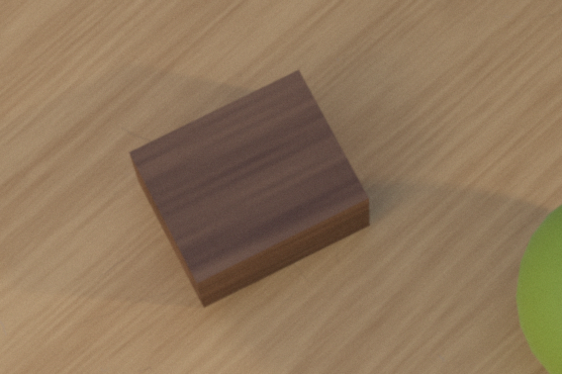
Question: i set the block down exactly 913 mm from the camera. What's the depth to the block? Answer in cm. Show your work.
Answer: Depth: about 91.3 cm (as stated)
So the depth is 91.3 cm.
